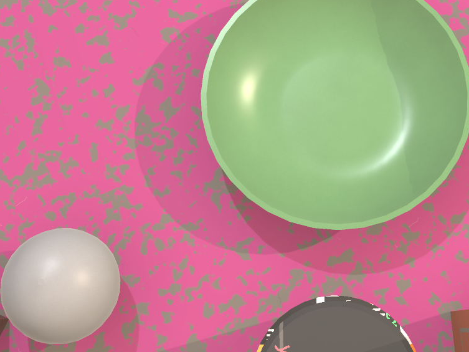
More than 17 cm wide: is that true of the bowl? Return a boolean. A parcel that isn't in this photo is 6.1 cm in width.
false
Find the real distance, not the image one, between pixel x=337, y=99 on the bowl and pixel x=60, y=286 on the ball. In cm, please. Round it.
18 cm
